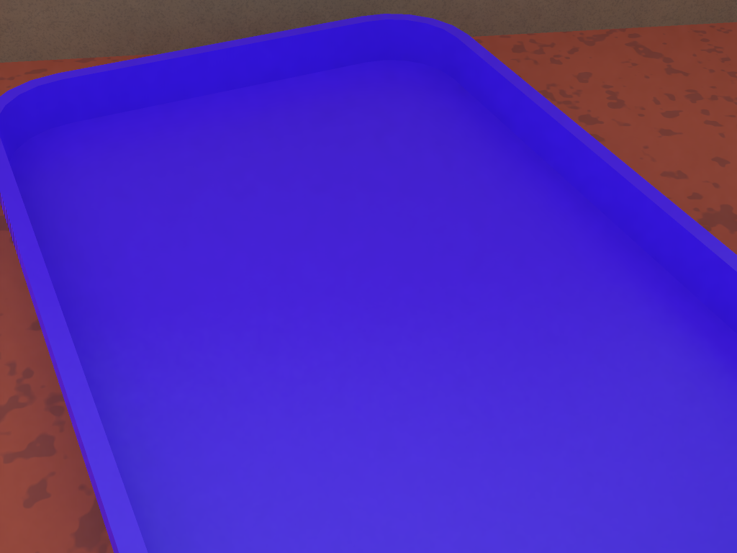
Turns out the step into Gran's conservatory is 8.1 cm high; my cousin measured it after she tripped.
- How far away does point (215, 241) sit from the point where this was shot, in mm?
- 246 millimeters.
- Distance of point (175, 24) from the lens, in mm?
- 324 millimeters.
